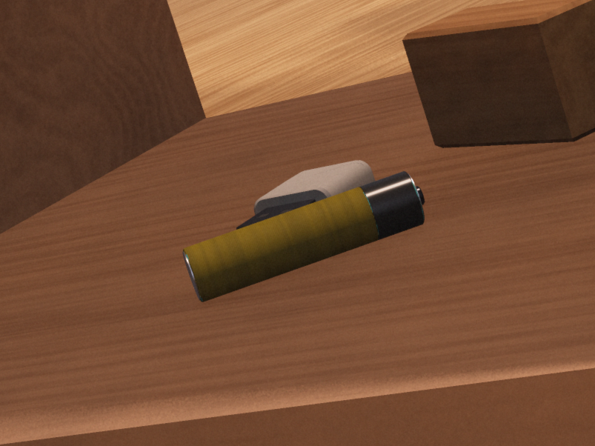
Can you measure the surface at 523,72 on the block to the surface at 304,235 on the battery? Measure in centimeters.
about 6.7 cm
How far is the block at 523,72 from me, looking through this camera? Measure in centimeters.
about 42.8 cm
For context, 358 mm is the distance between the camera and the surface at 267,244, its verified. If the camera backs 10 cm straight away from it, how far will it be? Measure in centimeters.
45.8 cm
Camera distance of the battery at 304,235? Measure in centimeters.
about 35.9 cm
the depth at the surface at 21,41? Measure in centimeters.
about 51.1 cm
